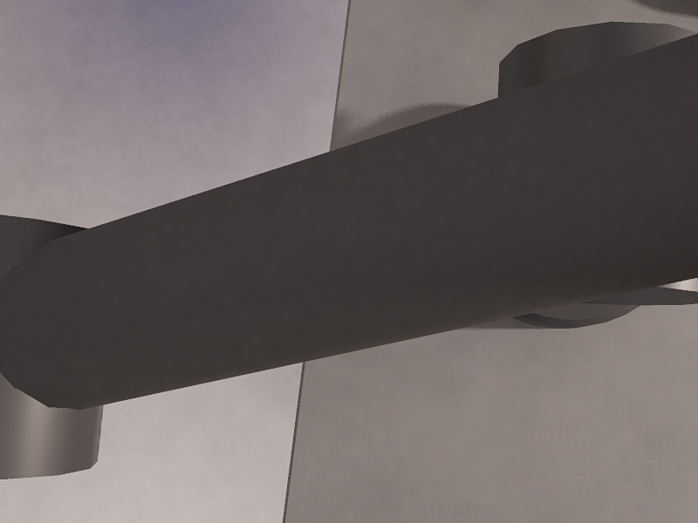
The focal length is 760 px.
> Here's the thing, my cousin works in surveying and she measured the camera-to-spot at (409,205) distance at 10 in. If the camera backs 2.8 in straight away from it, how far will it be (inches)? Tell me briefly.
Going by the figure you gave, it's 12.8 in.
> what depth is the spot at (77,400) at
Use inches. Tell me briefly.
The camera is 13 in from the spot at (77,400).
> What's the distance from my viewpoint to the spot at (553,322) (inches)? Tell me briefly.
Depth: 17 in.
